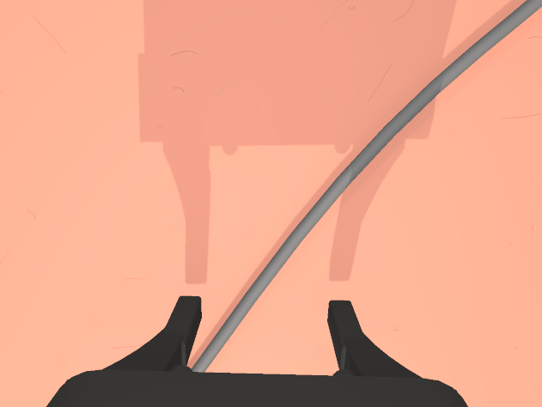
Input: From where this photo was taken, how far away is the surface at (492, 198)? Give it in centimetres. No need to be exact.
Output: 13
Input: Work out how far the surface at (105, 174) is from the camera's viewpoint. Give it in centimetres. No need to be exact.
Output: 13
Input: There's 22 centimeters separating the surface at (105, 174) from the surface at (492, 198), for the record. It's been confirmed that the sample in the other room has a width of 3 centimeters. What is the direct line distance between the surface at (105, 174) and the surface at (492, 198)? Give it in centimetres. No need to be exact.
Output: 22
